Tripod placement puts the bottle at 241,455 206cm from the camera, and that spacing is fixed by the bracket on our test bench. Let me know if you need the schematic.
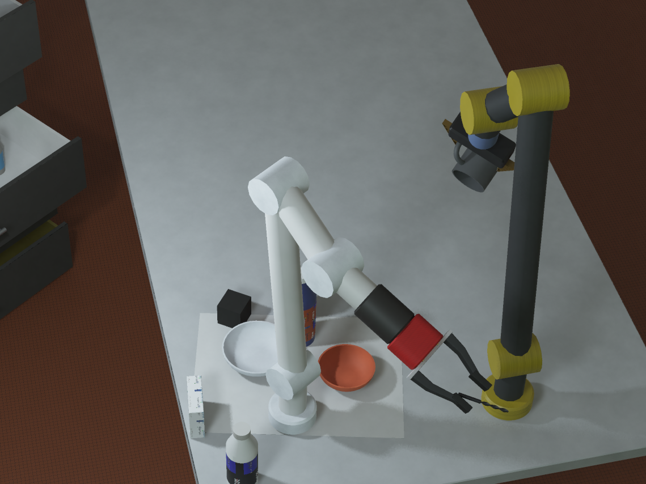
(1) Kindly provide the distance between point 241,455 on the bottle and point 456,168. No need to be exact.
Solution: 51cm
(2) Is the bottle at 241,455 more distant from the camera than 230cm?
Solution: no
